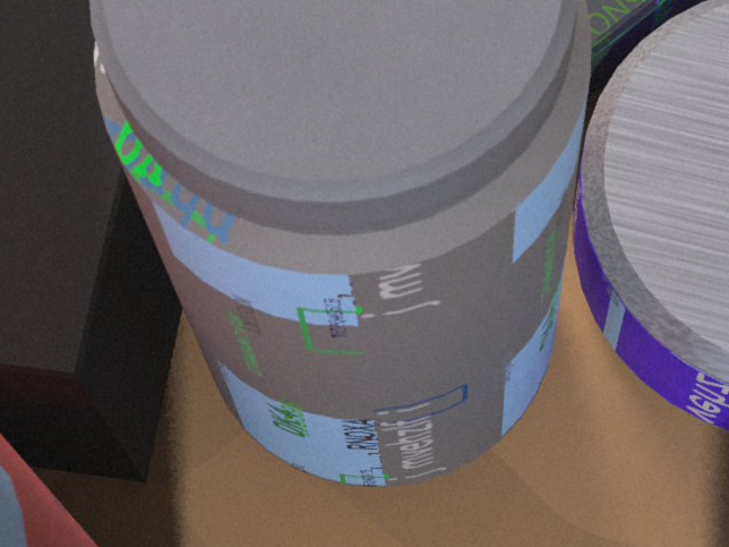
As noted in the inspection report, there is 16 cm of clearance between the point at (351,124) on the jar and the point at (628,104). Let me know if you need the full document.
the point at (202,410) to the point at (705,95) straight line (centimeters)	14.7
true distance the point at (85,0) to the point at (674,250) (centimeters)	14.5
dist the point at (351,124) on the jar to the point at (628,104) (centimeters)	16
